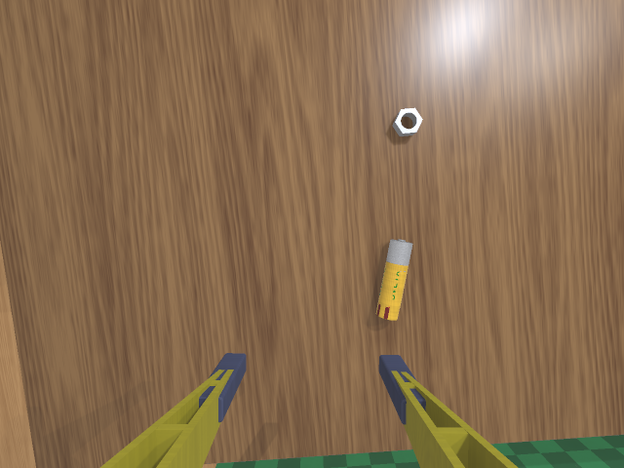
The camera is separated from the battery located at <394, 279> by 0.25 metres.
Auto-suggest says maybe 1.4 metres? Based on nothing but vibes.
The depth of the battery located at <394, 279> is 0.25 metres.
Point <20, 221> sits 0.27 metres from the camera.
